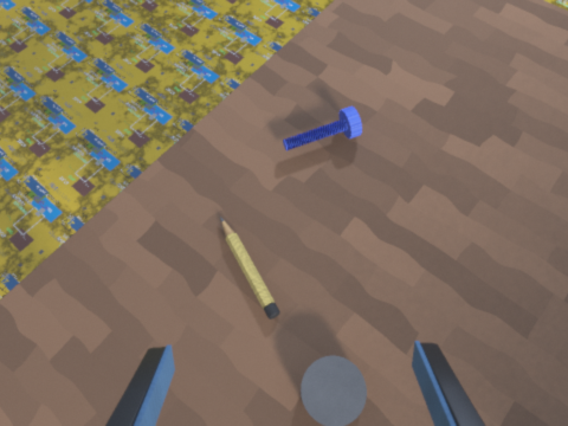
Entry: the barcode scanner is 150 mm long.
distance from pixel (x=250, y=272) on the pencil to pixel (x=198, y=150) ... 141 mm
